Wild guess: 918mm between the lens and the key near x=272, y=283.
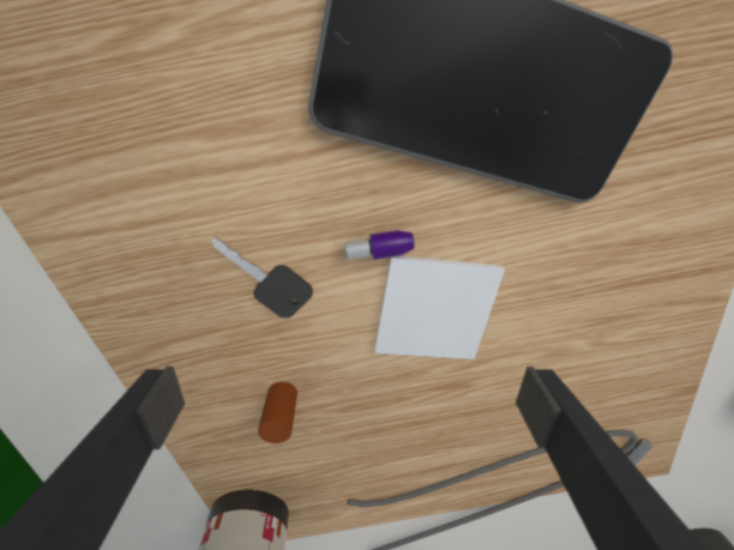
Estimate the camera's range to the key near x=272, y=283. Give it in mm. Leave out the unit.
183
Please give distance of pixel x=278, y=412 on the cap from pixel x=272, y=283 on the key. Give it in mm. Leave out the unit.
76
